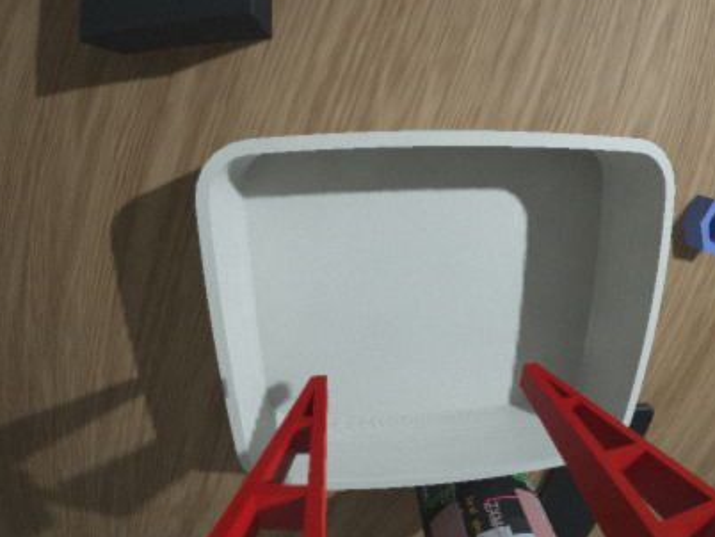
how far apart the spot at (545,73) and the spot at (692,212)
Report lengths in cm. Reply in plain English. The direct distance between the spot at (545,73) and the spot at (692,212) works out to 12.6 cm.
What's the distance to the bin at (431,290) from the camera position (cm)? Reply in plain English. The scene depth at the bin at (431,290) is 21.9 cm.
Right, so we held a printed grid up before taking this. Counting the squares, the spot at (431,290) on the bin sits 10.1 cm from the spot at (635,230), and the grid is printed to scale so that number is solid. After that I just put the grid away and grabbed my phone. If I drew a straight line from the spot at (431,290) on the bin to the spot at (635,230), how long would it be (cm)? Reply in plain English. The Euclidean distance from the spot at (431,290) on the bin to the spot at (635,230) measures 10.1 cm.
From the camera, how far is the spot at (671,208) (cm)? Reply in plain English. The depth of the spot at (671,208) is 14.5 cm.
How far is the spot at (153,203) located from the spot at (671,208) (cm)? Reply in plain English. A straight line from the spot at (153,203) to the spot at (671,208) would be 23.2 cm long.
